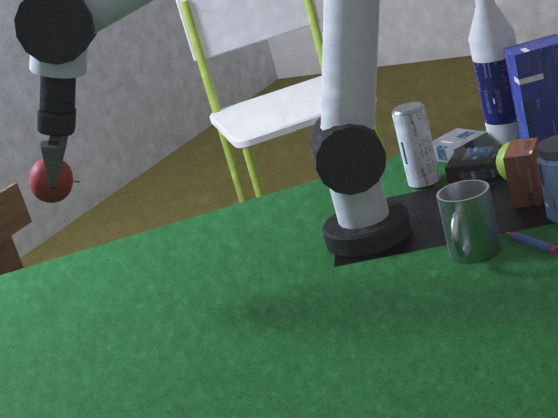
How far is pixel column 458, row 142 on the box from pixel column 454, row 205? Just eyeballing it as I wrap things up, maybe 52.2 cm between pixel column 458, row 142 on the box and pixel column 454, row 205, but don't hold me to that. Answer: 41.5 cm
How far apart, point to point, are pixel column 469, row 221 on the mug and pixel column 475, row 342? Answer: 21 cm
